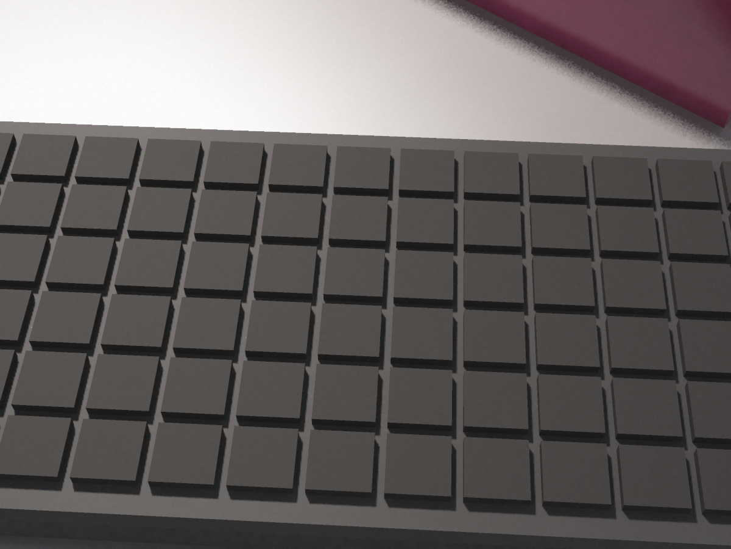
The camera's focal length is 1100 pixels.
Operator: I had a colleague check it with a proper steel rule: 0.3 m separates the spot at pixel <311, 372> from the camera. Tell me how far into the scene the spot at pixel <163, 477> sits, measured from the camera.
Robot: 0.278 m
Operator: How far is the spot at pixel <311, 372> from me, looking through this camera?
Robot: 0.3 m
